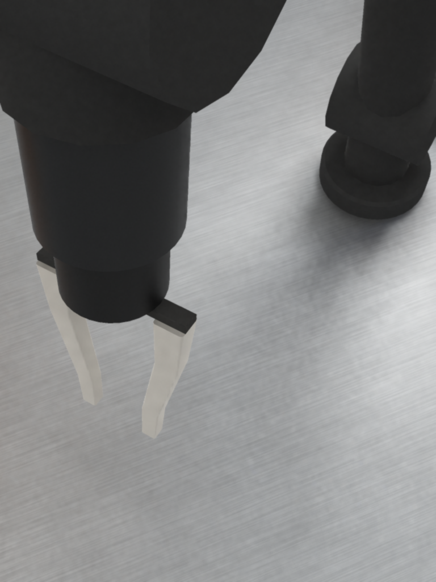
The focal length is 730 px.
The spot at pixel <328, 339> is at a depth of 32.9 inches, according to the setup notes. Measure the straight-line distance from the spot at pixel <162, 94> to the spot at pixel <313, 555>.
24.3 inches

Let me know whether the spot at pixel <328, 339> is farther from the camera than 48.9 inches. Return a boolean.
False

